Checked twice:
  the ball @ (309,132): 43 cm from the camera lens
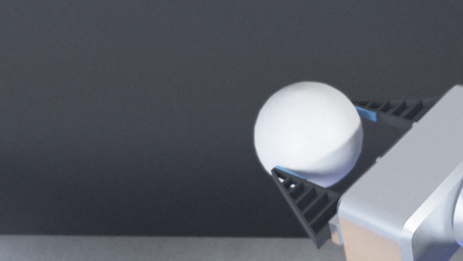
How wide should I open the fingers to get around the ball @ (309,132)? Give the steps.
Depth = 43.0 cm (your figure)
Endpoints: (257, 120), (361, 144)
Span in pixels = √((361 − 257)² + (144 − 120)²) = 107 px
Focal length ≈ 720 px
Real span = depth × span in pixels / focal length = 43.0 × 107 / 720 = 6.4 cm
